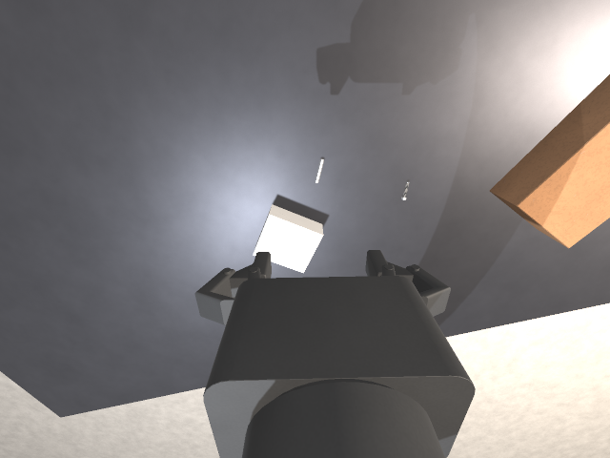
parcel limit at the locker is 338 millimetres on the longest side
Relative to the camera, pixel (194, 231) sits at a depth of 390 millimetres.
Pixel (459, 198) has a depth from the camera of 363 millimetres.
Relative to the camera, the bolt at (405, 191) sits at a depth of 354 millimetres.
